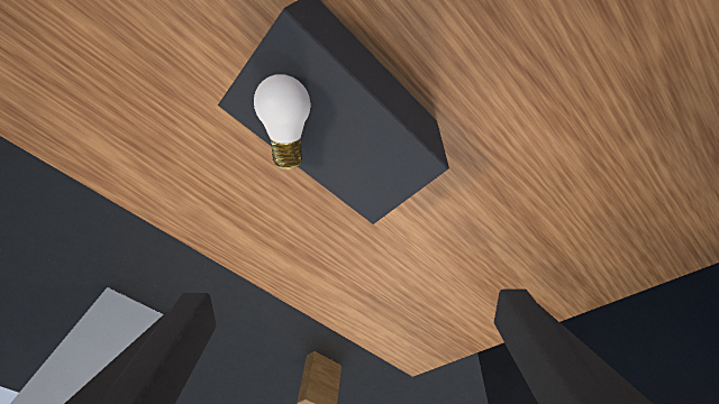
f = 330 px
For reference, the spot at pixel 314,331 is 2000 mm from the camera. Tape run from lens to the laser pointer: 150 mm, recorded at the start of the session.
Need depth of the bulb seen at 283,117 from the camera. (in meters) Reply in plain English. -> Along the camera's viewing axis, the bulb seen at 283,117 is 0.131 meters out.
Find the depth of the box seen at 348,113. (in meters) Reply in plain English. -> The box seen at 348,113 sits 0.152 meters from the camera.
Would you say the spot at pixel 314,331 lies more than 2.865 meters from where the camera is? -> no
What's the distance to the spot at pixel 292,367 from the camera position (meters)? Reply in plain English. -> The scene depth at the spot at pixel 292,367 is 2.297 meters.
